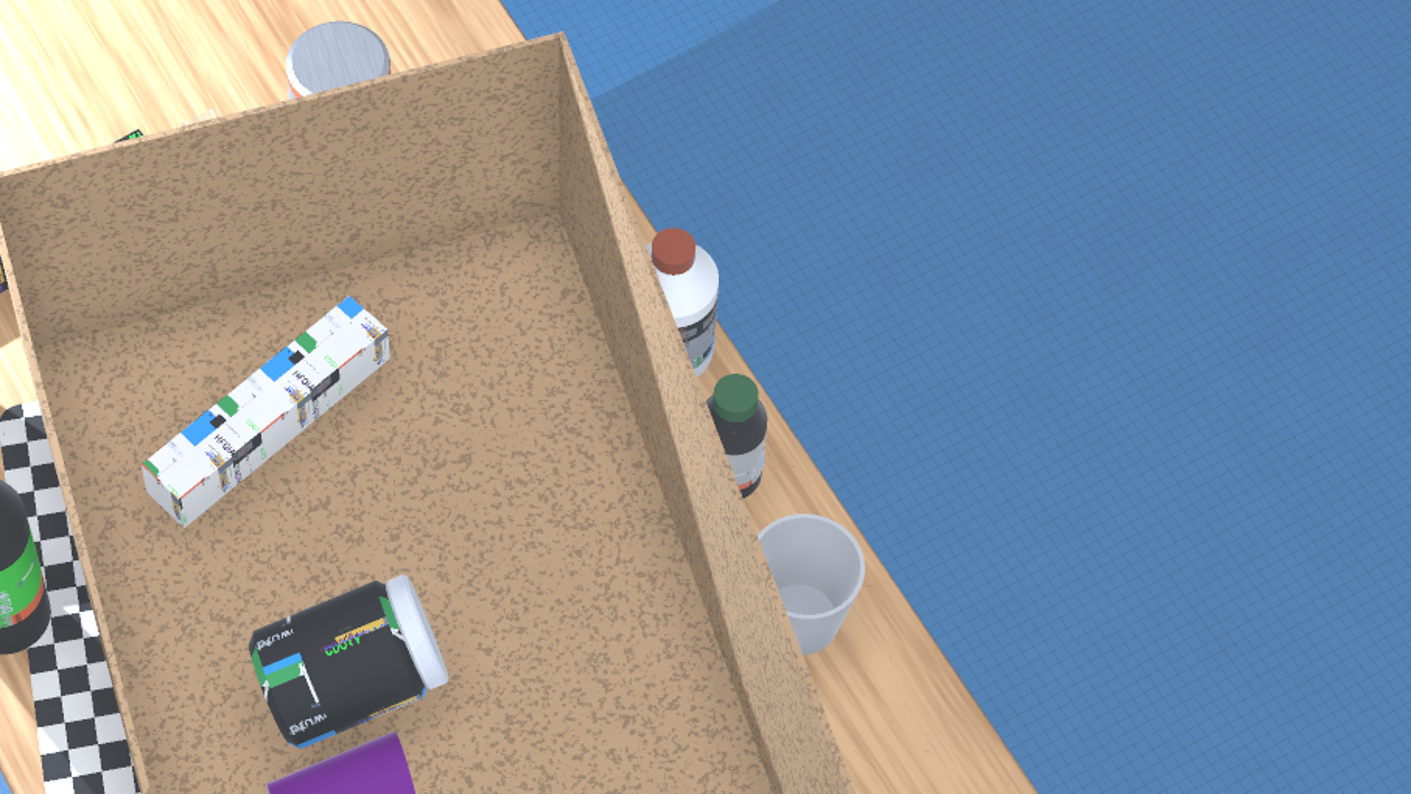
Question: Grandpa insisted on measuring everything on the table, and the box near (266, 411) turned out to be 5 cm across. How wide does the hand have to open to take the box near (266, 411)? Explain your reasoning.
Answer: Real size ~ 5.0 cm (from the question)
So the width is 5.0 cm.
